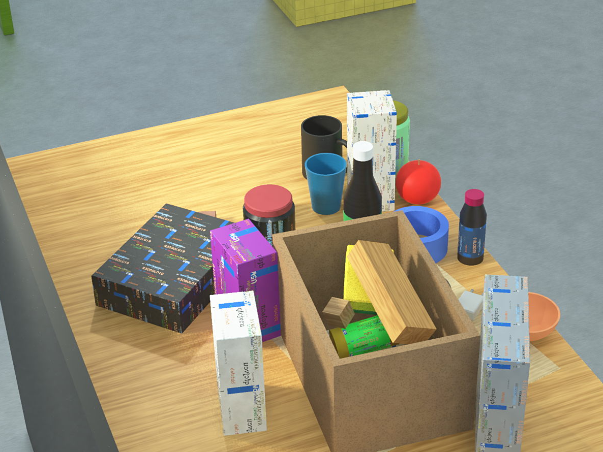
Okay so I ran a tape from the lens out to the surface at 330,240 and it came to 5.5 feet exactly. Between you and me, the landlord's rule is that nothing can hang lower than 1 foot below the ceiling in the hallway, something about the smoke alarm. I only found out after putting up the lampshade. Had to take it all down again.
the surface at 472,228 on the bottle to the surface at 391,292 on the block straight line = 1 foot.
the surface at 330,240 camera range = 5.5 feet.
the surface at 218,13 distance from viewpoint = 12.7 feet.
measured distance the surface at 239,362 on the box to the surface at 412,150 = 5.9 feet.
